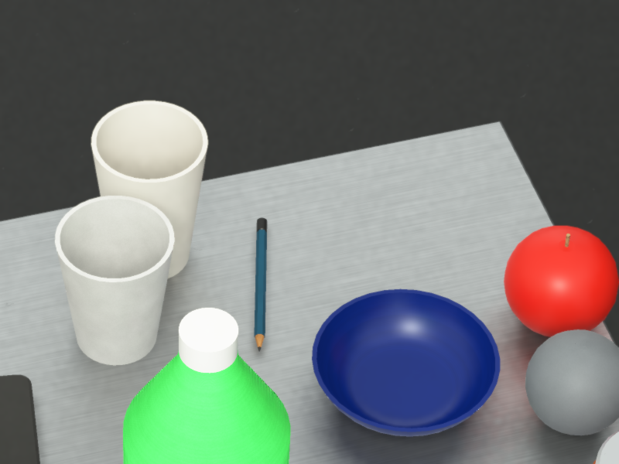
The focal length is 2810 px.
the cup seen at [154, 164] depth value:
1.86 m.
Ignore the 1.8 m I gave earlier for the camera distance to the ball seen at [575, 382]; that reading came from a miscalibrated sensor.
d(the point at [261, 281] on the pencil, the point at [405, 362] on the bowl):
0.11 m.
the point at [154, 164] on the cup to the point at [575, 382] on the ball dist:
0.32 m.
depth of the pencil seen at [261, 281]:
1.85 m.
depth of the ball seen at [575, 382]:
1.74 m.
